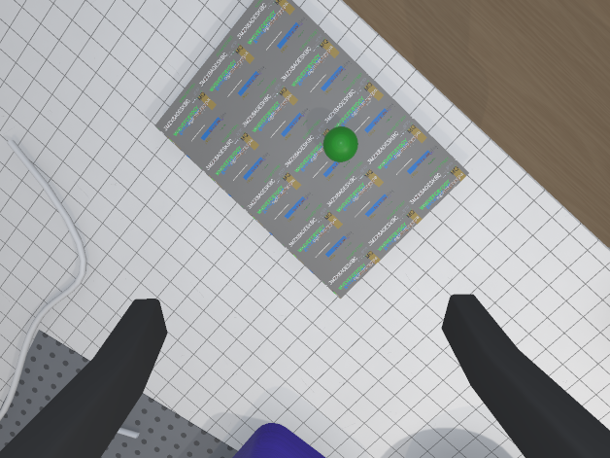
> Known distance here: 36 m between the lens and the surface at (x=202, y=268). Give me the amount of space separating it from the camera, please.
36 m can't be right. It looks like about 35.9 centimeters.
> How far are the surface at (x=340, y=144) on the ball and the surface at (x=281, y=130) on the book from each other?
6.2 centimeters
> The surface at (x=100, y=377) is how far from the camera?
8.6 centimeters
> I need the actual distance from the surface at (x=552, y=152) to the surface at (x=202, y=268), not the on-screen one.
103.6 centimeters
